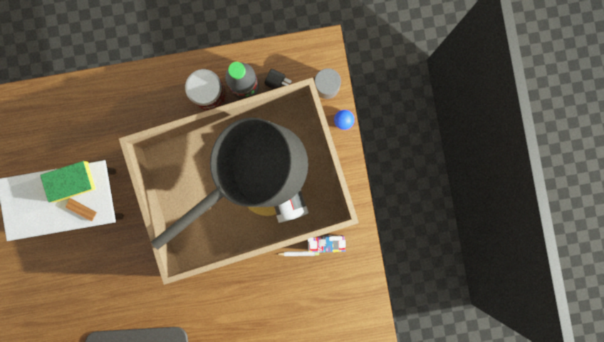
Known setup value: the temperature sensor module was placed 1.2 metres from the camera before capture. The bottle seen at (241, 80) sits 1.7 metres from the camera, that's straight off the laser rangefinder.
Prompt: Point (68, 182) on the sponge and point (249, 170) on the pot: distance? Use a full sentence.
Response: The straight-line distance between point (68, 182) on the sponge and point (249, 170) on the pot is 0.37 metres.

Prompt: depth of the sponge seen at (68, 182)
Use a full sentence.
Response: The distance from the camera to the sponge seen at (68, 182) is 1.68 metres.

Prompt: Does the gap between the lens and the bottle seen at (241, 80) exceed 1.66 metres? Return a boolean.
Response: true

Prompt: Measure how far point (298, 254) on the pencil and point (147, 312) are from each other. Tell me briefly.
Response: Straight-line distance, point (298, 254) on the pencil to point (147, 312): 0.36 metres.

